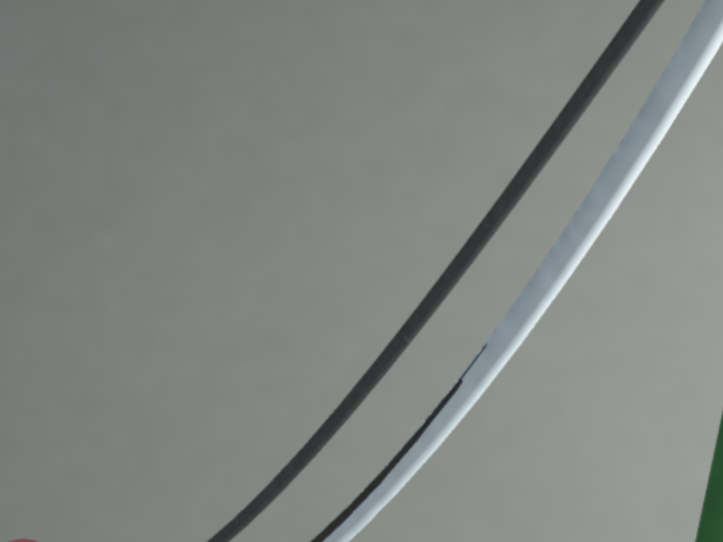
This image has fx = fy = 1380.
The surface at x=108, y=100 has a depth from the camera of 84.9cm.
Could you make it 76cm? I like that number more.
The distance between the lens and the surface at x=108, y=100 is 84.9cm.
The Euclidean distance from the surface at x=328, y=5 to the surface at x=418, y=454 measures 58.1cm.
